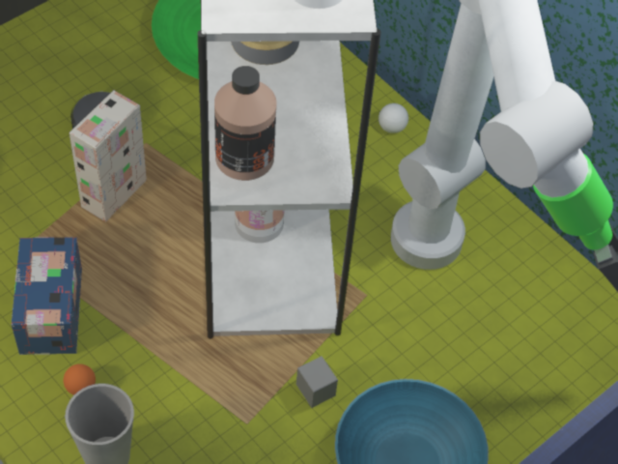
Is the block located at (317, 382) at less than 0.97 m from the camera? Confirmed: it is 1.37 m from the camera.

No.

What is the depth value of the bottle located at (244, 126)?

That's 1.19 m.

